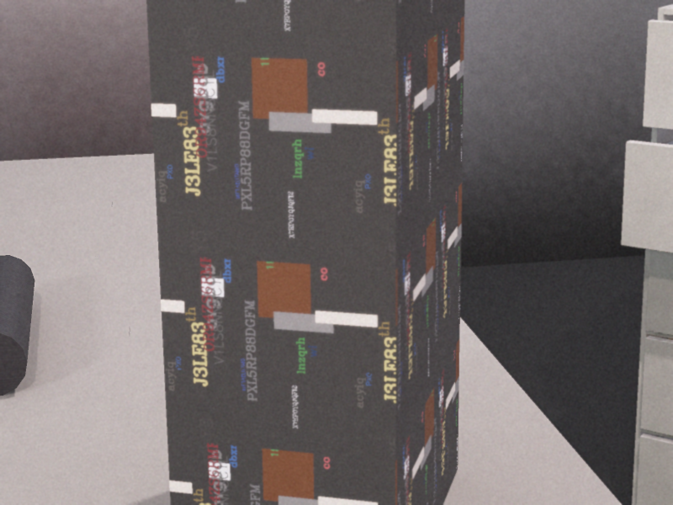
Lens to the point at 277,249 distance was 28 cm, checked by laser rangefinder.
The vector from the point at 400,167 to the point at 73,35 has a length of 227.2 cm.
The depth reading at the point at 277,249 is 28 cm.
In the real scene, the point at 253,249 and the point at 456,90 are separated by 7.7 cm, point to point.
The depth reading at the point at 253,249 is 28.1 cm.
